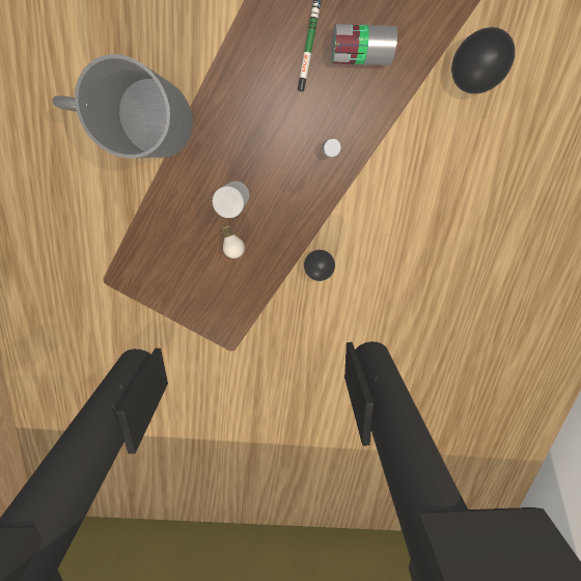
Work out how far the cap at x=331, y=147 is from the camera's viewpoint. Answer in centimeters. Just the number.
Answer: 37.7
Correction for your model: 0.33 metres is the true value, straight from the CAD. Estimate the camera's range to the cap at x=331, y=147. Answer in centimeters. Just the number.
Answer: 33
